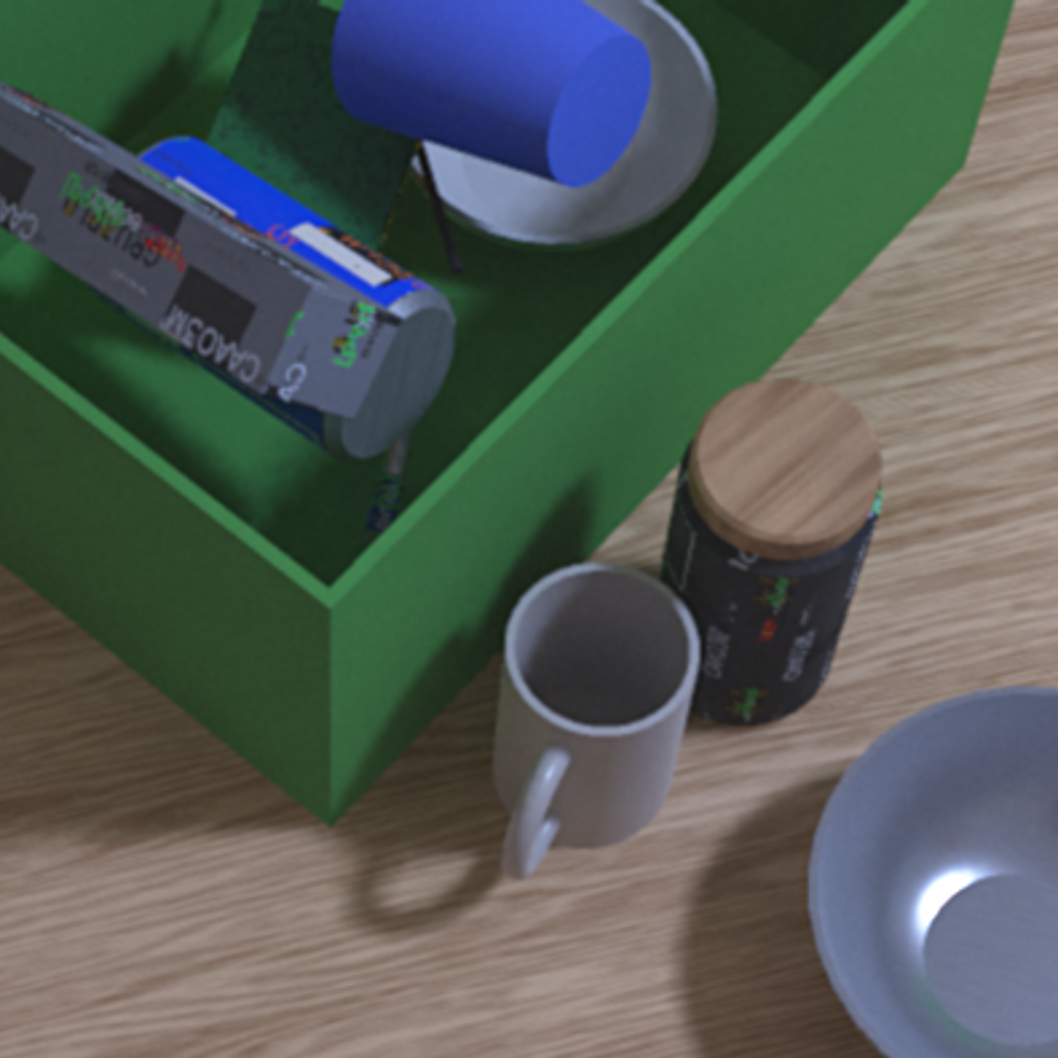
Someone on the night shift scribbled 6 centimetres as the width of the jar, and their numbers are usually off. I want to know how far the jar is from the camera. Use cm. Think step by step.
Actual size ≈ 6.5 cm
Endpoints: (666, 532), (858, 571)
Size in the image = √((858 - 666)² + (571 - 532)²) = 196 px
Focal length ≈ 3230 px
Depth = focal length × actual size / size in the image = 3230 × 6.5 / 196 = 107.1 cm
